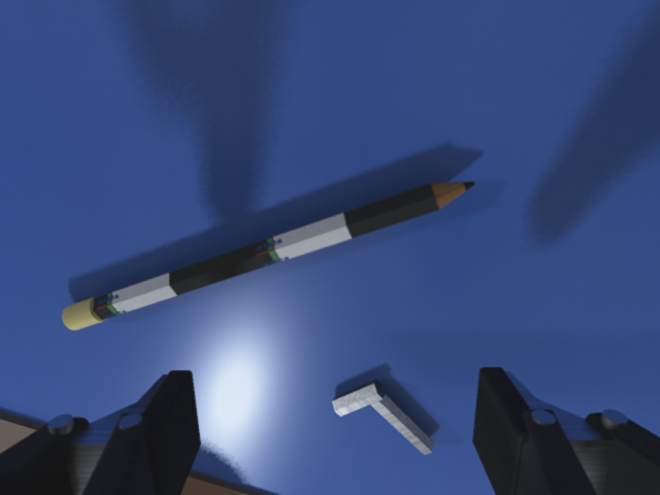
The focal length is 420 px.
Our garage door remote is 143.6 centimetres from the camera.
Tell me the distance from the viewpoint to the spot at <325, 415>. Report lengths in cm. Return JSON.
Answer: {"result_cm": 16.6}
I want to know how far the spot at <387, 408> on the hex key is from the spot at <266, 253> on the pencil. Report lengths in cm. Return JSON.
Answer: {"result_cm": 7.8}
